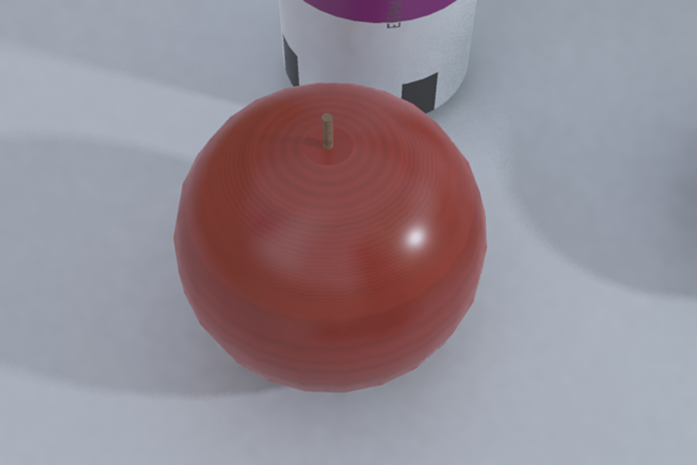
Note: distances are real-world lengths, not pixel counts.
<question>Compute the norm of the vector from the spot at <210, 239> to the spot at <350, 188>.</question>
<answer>Roughly 4 centimeters</answer>
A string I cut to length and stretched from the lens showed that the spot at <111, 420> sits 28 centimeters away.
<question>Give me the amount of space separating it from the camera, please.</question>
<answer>28 centimeters</answer>
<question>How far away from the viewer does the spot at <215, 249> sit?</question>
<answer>Roughly 24 centimeters</answer>
